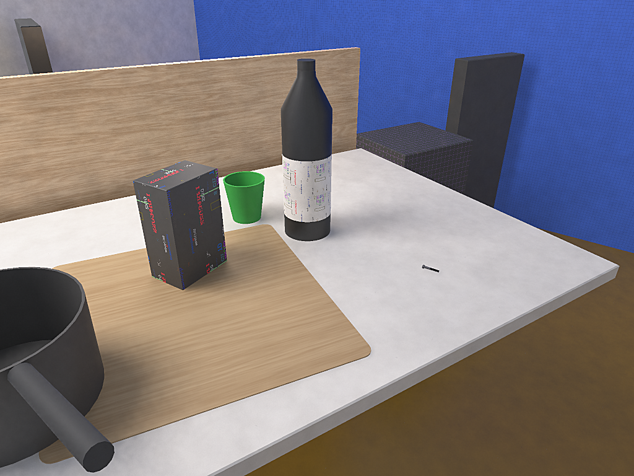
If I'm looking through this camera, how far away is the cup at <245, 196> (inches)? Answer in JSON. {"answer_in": 35}
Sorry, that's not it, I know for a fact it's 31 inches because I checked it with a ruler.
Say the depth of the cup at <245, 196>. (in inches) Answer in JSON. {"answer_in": 31}
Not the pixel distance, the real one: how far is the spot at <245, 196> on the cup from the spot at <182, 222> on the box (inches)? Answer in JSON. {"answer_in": 8}
